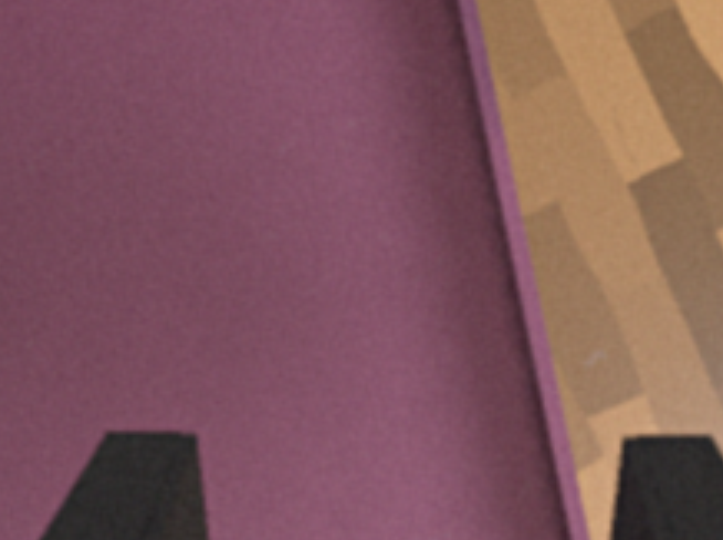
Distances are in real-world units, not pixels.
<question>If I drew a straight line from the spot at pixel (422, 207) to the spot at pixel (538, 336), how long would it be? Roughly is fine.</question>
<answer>About 4 centimeters.</answer>
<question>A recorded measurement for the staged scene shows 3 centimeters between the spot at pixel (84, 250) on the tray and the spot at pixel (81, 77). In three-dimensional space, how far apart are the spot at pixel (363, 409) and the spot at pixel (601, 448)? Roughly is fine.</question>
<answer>I get 4 centimeters.</answer>
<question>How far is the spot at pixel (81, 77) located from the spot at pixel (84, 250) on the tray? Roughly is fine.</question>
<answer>It's 3 centimeters, as stated.</answer>
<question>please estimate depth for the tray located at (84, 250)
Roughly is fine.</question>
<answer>The depth is 16 centimeters.</answer>
